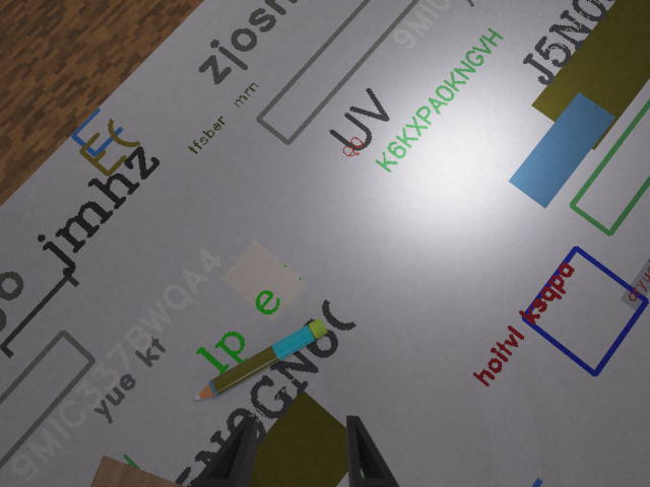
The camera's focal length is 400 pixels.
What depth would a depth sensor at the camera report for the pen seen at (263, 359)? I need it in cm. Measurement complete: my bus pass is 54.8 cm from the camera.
23.7 cm

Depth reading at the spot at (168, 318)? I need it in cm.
25.2 cm

